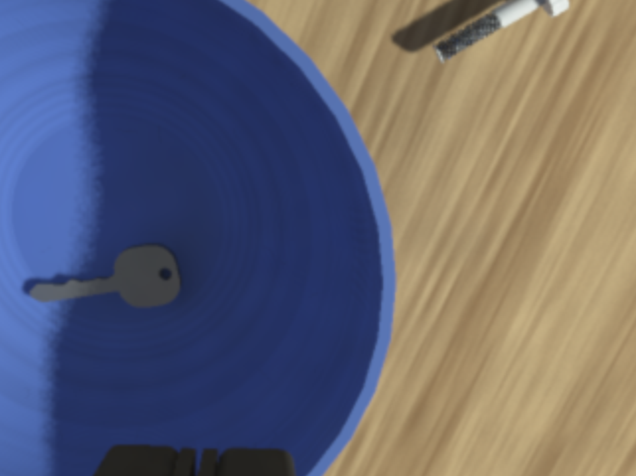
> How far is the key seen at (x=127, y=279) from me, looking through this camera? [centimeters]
25.7 centimetres
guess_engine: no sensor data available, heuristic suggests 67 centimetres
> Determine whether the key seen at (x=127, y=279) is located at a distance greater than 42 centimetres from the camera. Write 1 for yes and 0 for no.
0
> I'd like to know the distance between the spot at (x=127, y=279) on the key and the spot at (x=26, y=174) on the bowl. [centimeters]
4.3 centimetres
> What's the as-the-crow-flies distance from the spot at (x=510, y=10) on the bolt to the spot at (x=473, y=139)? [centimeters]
3.8 centimetres
